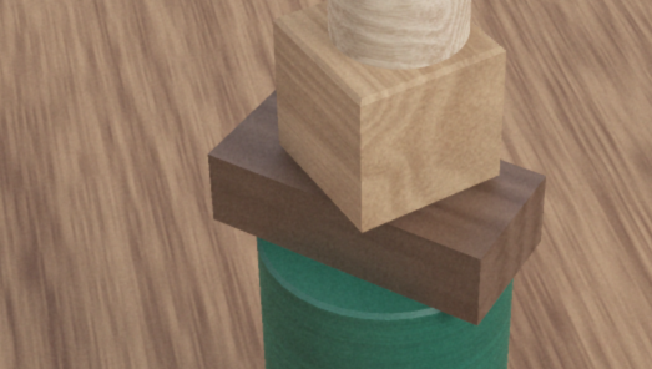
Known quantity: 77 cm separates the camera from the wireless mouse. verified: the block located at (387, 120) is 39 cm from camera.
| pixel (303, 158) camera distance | 42.5 cm. |
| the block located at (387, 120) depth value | 39 cm. |
